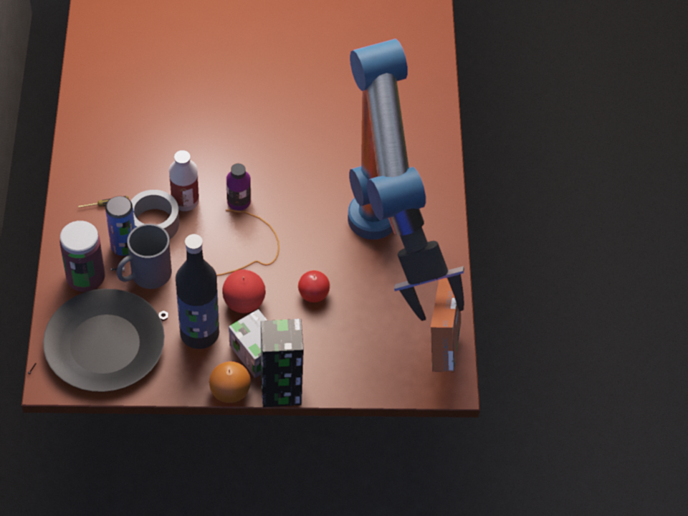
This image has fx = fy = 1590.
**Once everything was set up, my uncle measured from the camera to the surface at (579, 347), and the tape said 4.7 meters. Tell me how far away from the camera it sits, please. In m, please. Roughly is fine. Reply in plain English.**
That's 4.7 meters.

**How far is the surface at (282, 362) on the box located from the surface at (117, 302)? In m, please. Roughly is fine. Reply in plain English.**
Straight line: 0.5 meters.

